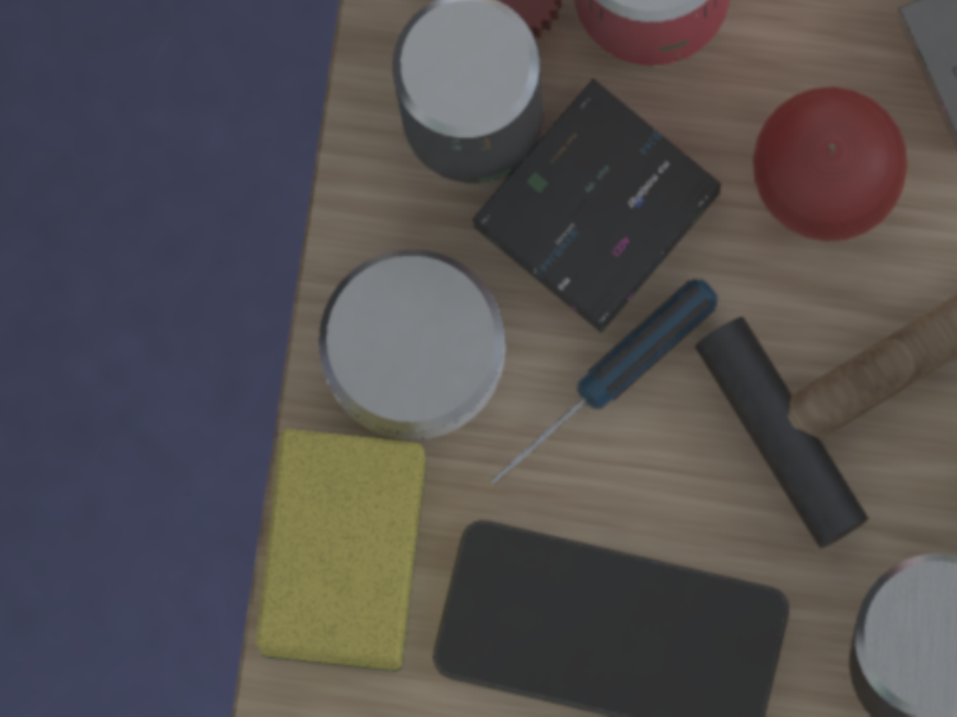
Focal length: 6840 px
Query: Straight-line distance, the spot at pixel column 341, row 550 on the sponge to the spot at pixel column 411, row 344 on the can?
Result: 0.1 m
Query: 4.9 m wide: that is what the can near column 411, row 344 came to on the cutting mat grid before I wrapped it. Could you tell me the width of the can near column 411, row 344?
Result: I think there's been a mix-up: it looks like 0.08 m, not 4.9 m.
